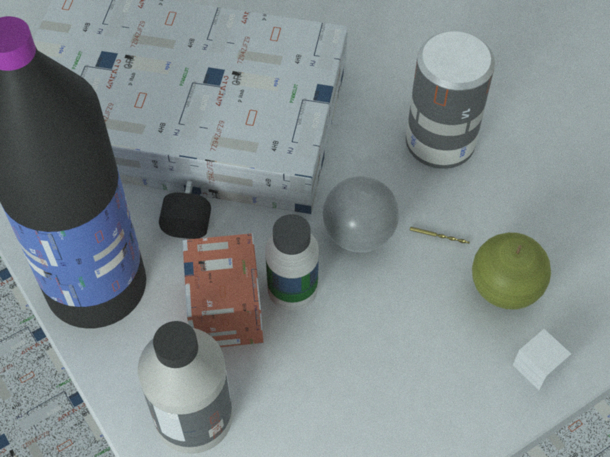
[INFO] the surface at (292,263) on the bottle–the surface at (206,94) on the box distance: 8 inches
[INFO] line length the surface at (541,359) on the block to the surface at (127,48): 19 inches
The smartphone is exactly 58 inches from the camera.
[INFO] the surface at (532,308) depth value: 34 inches
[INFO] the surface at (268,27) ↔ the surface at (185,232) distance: 9 inches
